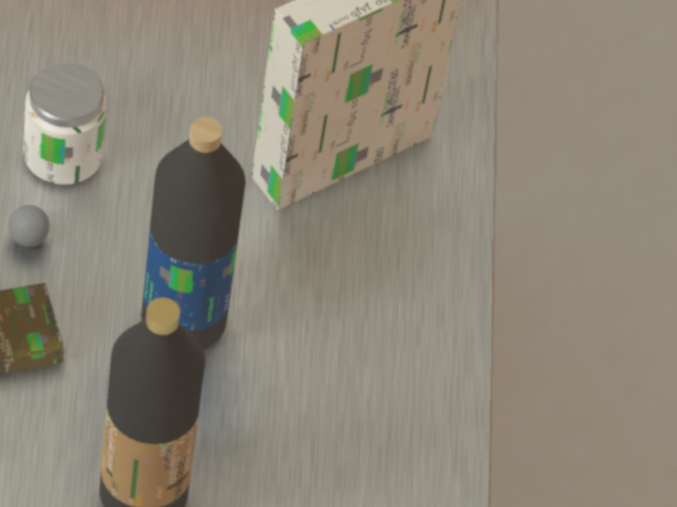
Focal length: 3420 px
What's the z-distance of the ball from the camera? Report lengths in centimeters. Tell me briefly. The ball sits about 349 centimeters away.
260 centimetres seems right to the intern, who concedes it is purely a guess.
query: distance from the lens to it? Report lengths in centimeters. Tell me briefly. The camera is 349 centimeters from the ball.
